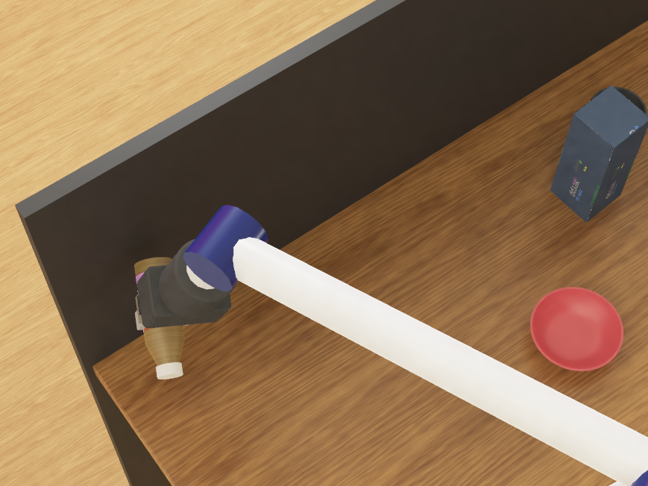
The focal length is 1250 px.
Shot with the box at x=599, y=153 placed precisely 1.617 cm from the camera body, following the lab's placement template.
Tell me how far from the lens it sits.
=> About 1.617 m, going by the photo. Is 1.617 cm a typo?
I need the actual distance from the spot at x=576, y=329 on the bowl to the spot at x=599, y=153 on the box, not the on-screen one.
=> Approximately 0.237 m.
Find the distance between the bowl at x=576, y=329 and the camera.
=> Roughly 1.663 m from the viewpoint.
